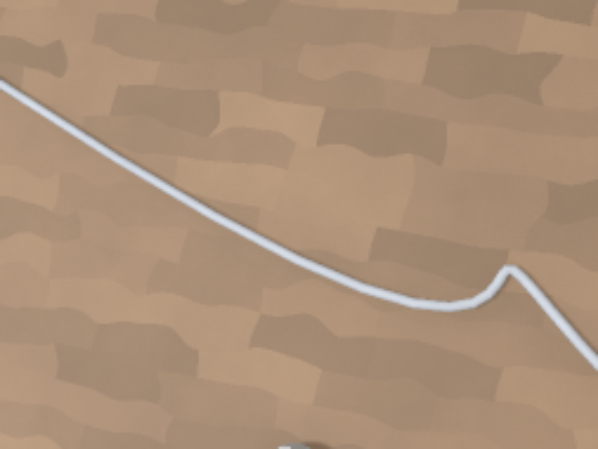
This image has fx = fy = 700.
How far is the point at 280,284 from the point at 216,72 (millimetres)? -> About 110 millimeters
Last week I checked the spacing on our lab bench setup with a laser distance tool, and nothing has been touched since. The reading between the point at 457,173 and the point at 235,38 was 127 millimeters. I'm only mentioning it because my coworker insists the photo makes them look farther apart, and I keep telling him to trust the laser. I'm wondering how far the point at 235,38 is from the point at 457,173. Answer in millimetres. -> 127 millimeters
